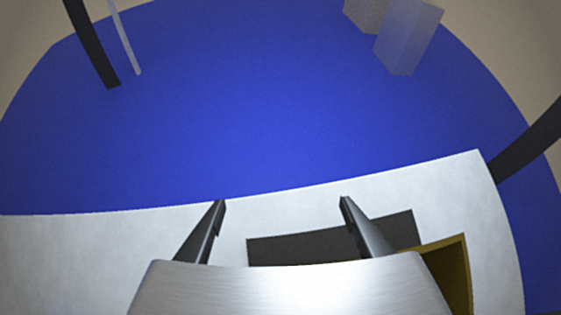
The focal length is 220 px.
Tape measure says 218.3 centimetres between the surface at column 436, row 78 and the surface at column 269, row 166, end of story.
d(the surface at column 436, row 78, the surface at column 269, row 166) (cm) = 218.3
